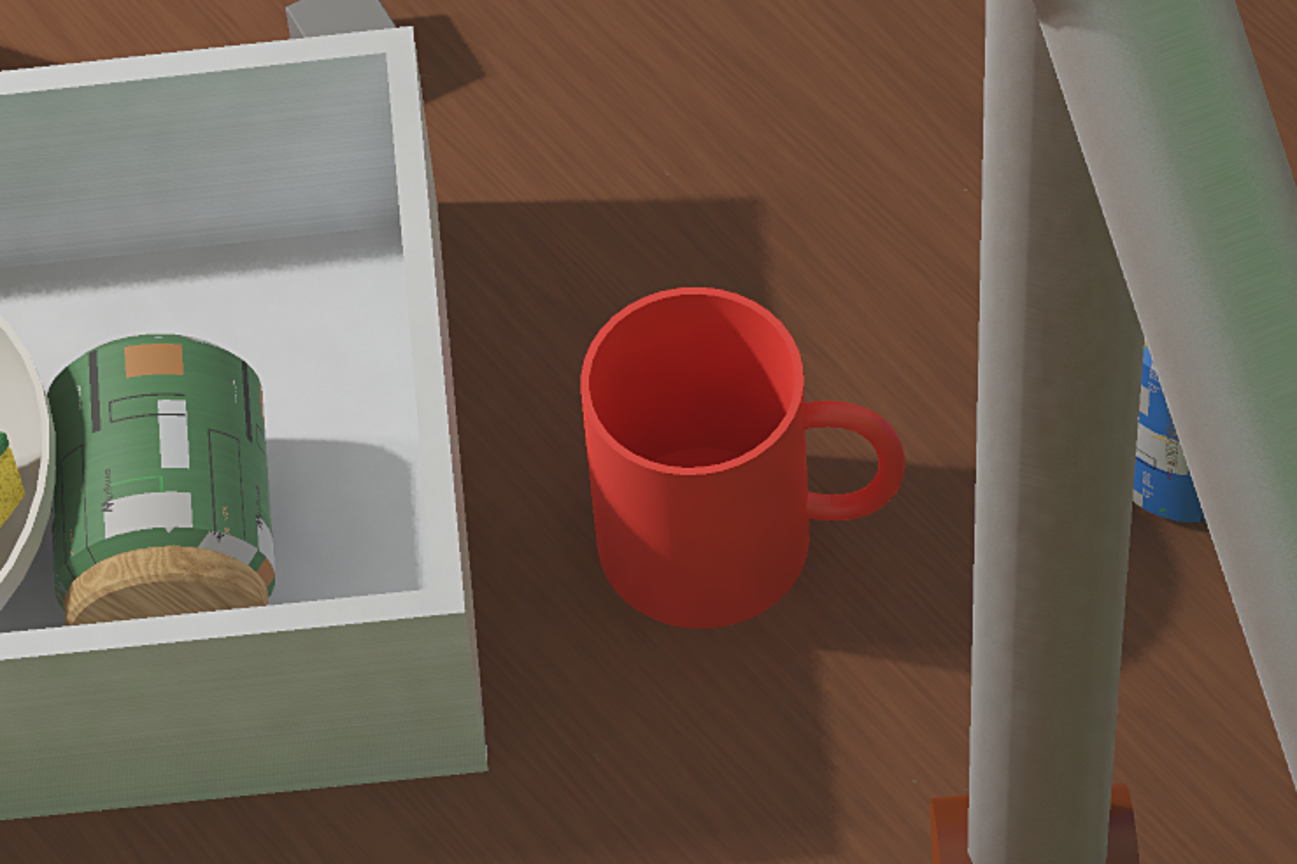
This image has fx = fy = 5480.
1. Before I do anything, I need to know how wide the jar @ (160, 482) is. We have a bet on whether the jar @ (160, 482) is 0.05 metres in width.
0.08 metres or so.
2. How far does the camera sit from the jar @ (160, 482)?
2.04 metres.
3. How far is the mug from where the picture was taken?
The depth is 2.1 metres.
